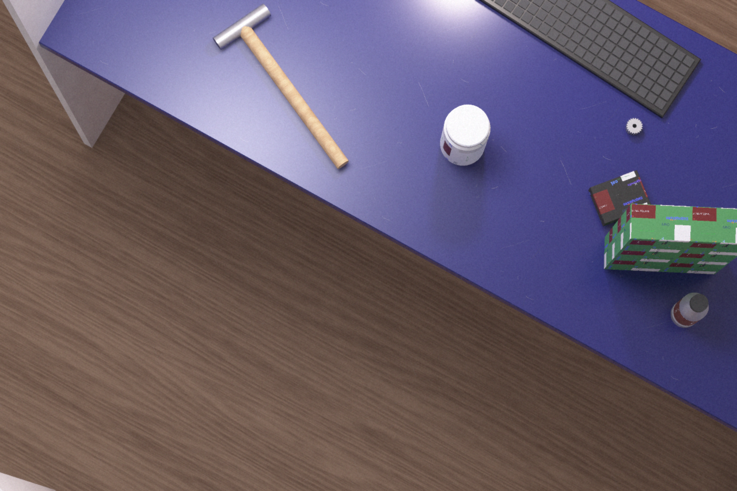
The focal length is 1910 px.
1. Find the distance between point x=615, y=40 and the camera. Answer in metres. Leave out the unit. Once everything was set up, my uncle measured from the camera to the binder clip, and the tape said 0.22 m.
3.44
